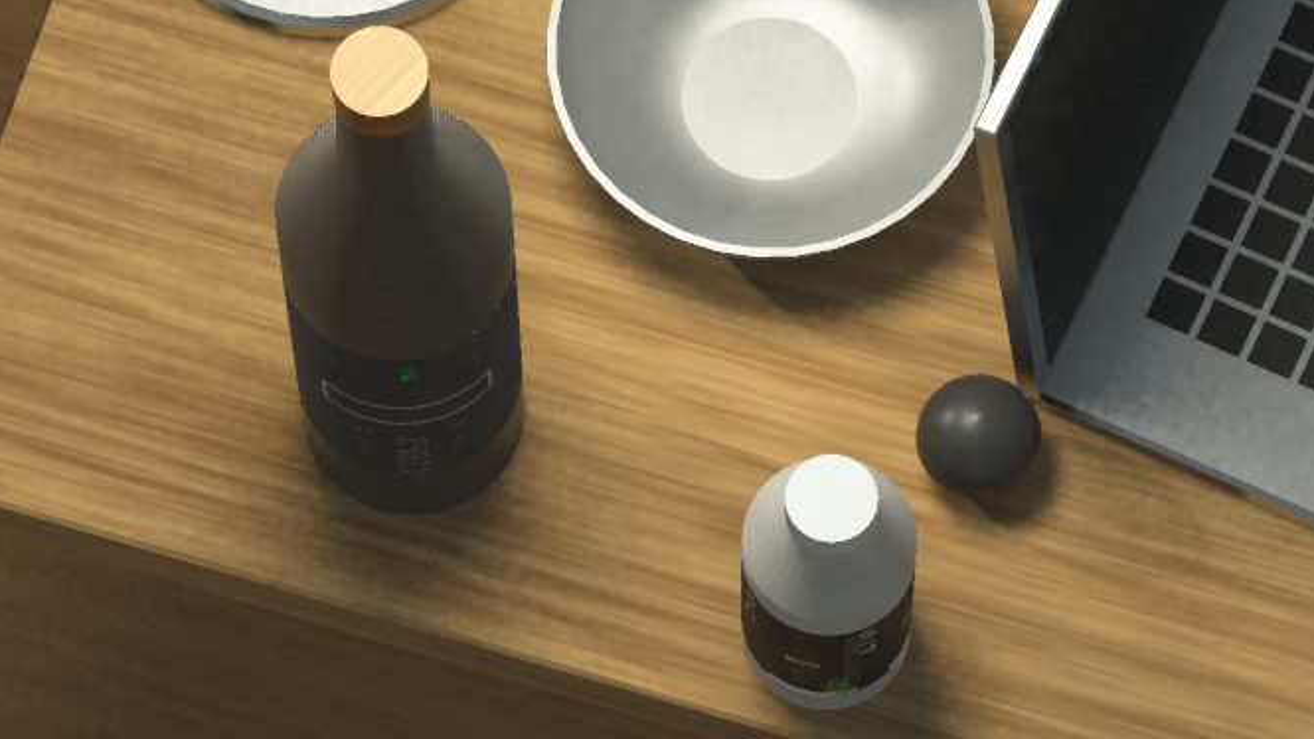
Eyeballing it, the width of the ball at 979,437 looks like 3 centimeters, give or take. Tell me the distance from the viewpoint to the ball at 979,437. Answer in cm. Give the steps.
Real size: about 4.2 cm
Opposite edges: (935, 392), (1023, 480)
Size in pixels = sqrt((1023 - 935)^2 + (480 - 392)^2) = 124 px
Focal length: about 7590 px
Distance = focal length * real size / size in pixels = 7590 * 4.2 / 124 = 257.1 cm
